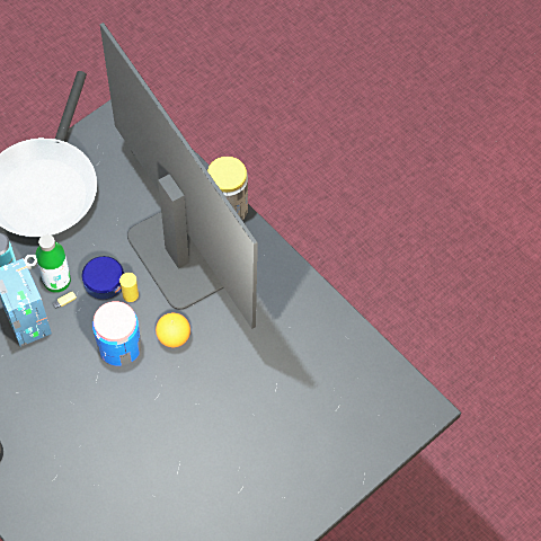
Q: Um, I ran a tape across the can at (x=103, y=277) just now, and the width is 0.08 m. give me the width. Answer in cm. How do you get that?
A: True size = 8.0 cm (given)
There's nothing to calculate: the width is 8.0 cm.
